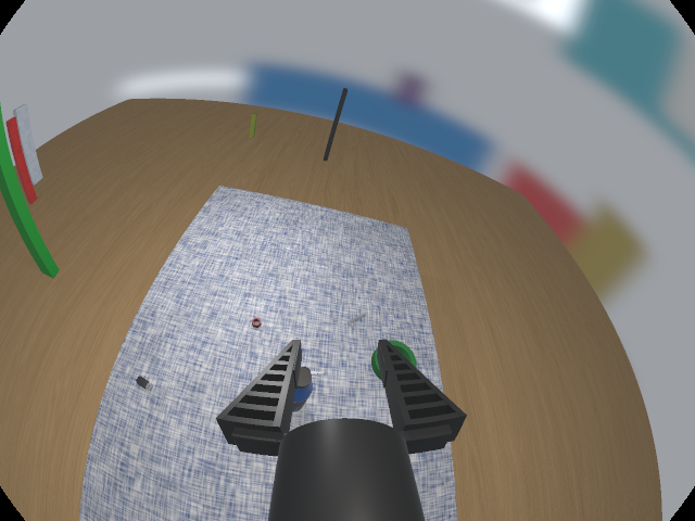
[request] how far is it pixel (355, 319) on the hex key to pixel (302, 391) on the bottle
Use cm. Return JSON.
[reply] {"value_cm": 29}
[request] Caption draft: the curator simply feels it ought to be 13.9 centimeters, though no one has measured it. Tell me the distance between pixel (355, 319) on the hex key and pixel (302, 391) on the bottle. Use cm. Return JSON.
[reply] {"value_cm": 29}
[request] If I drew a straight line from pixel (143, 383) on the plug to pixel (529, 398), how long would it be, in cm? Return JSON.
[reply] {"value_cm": 194.4}
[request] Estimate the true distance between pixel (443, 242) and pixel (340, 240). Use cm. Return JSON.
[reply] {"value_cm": 162.6}
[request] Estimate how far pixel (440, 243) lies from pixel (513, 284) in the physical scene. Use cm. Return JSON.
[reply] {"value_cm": 84.1}
